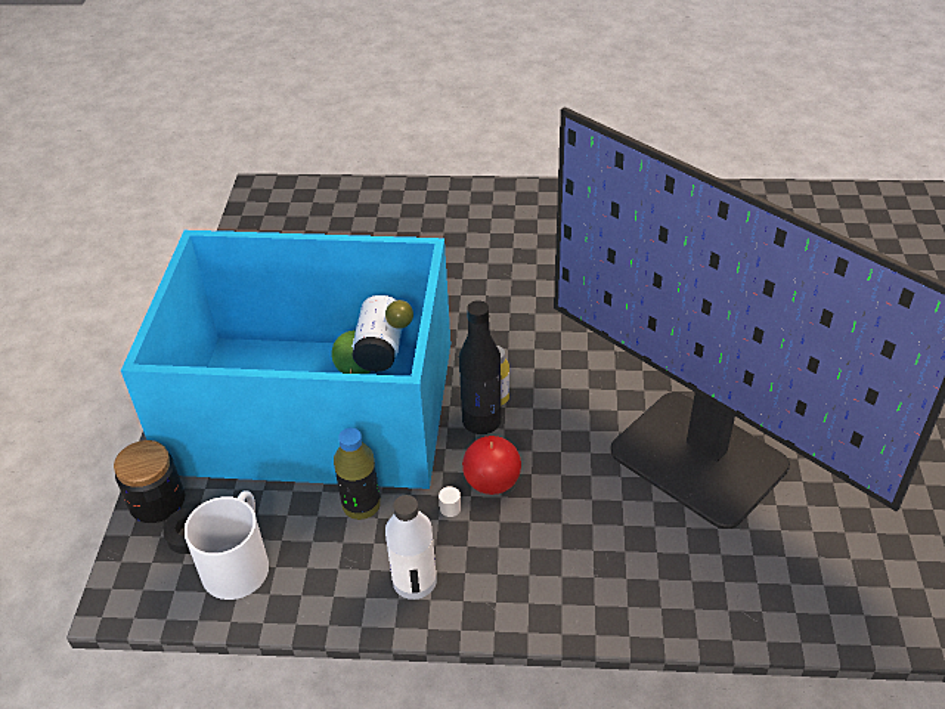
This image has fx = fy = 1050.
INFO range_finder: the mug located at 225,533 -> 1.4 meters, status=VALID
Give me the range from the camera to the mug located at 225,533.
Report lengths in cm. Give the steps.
Distance from the camera = 140.0 cm, as given
No estimate is needed, so the answer is 140.0 cm.
